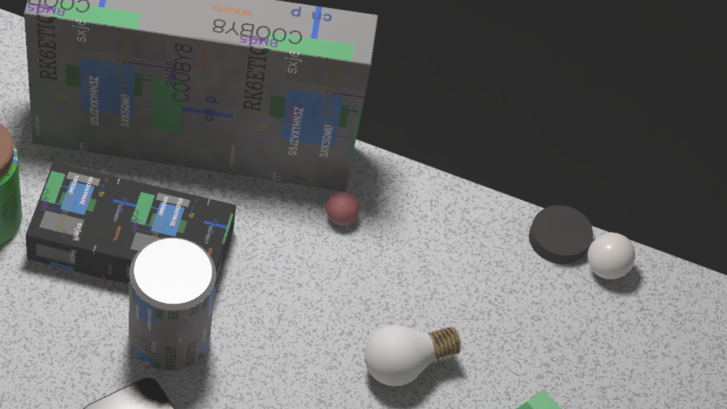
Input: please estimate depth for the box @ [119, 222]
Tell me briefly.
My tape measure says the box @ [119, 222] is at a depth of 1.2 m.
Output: Relative to the camera, the box @ [119, 222] sits at a depth of 1.2 m.
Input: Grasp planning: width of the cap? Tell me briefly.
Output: The true width of the cap is 0.04 m.
